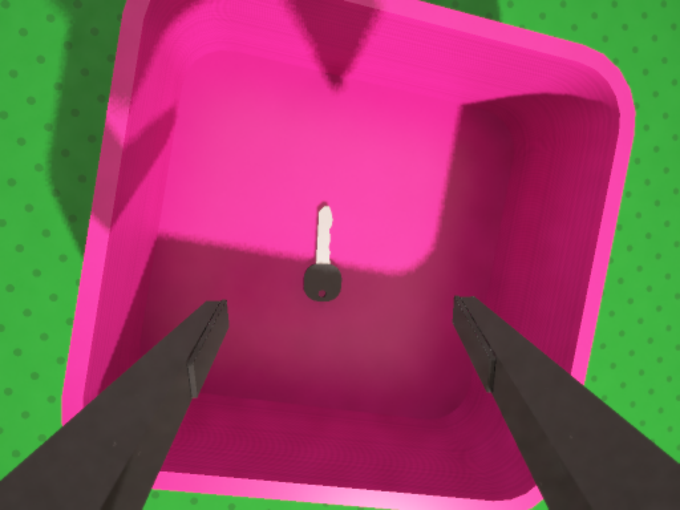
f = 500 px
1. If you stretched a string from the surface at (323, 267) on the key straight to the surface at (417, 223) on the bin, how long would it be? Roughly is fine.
approx. 6 cm
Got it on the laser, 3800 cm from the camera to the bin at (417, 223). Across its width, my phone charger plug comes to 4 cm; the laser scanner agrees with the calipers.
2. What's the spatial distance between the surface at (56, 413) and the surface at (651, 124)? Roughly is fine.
approx. 35 cm
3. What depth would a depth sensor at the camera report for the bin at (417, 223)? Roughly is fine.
About 26 cm, going by the photo. Is 3800 cm a typo?
